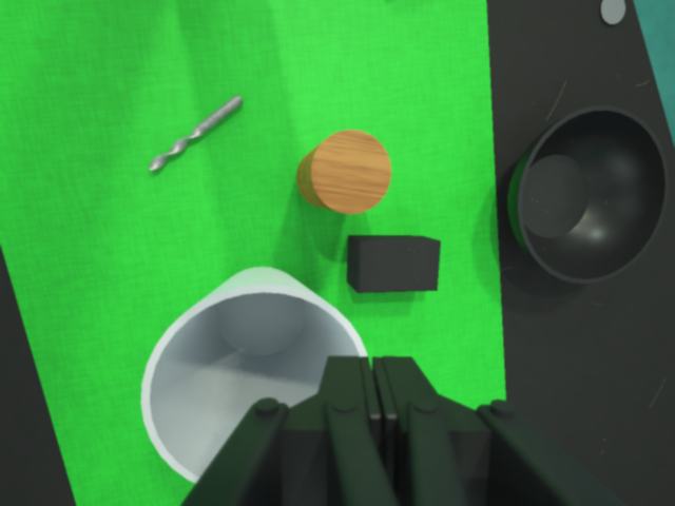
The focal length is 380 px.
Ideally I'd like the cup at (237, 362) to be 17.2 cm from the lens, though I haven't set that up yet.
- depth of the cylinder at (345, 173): 17.9 cm.
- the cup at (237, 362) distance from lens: 24.3 cm.
